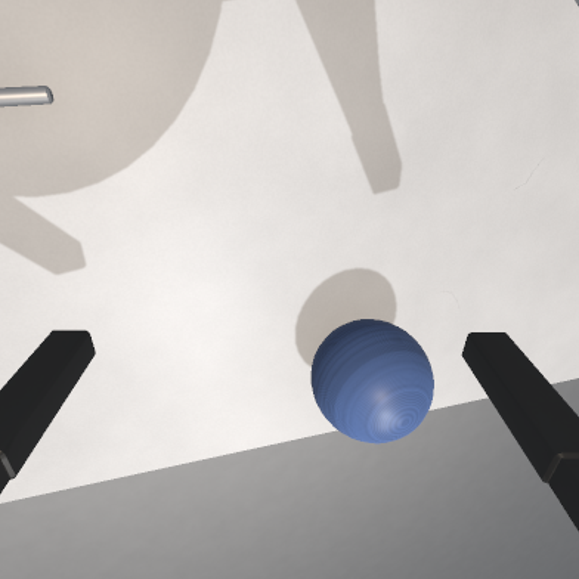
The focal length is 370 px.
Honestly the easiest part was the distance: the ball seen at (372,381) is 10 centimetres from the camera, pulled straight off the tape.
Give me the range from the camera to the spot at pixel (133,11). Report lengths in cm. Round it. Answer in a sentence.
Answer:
It's 7 centimetres away.
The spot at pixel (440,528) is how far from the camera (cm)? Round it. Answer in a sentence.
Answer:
It's 139 centimetres away.
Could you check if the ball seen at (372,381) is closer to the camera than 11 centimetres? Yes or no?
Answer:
Yes.
